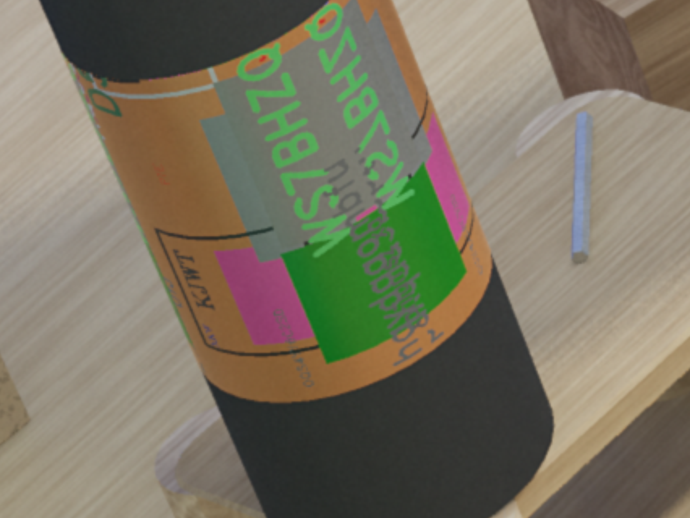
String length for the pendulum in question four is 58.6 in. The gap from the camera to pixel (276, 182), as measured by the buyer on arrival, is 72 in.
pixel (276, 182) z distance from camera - 72 in
